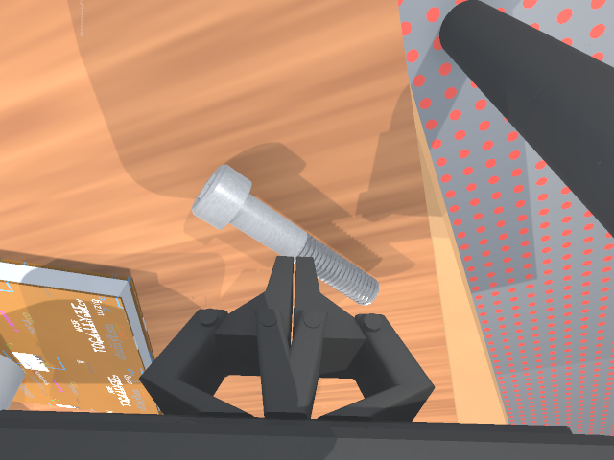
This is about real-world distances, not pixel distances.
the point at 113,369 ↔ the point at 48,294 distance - 2.6 inches
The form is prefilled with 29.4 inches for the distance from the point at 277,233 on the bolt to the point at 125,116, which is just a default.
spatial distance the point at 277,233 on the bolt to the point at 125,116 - 2.3 inches
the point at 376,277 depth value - 5.6 inches
